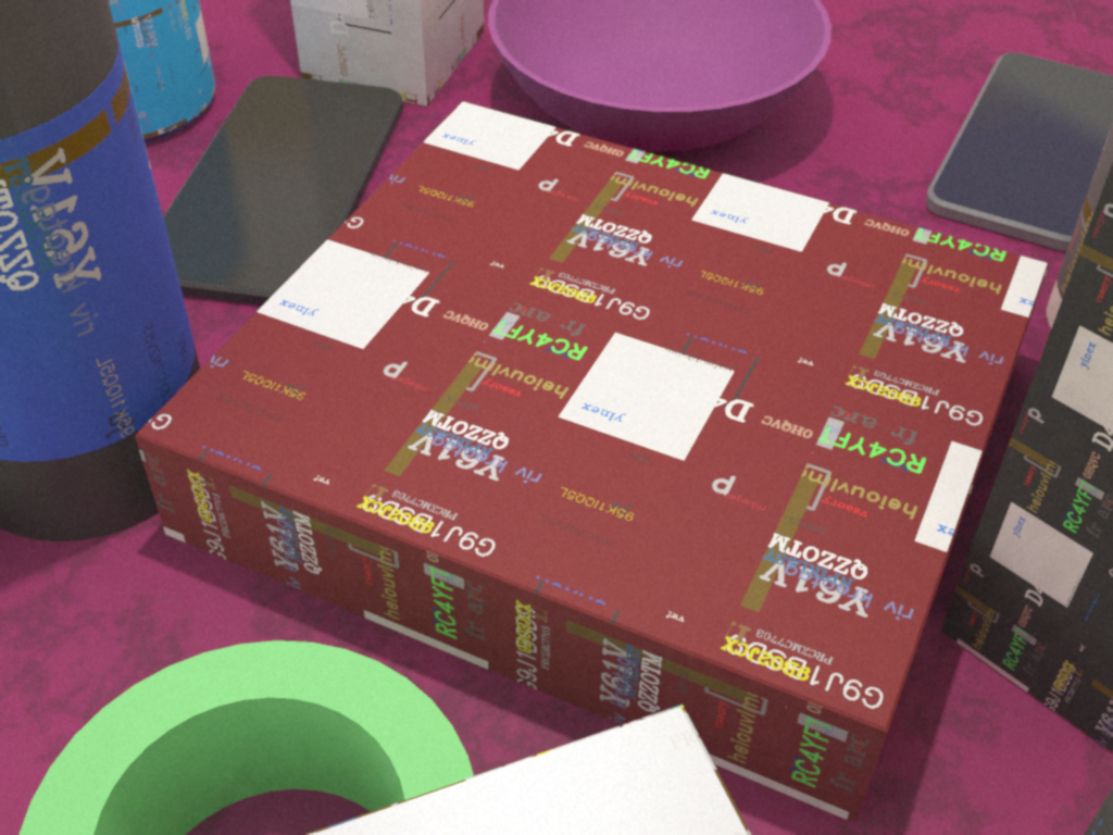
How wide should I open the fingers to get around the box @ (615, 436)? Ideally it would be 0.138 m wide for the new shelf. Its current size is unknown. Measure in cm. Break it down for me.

Distance ~ 42.0 cm
Endpoints: (263, 305), (952, 543)
Span in the image = sqrt((952 - 263)**2 + (543 - 305)**2) = 729 px
Focal length ~ 1320 px
True span = distance * span in the image / focal length = 42.0 * 729 / 1320 = 23.2 cm
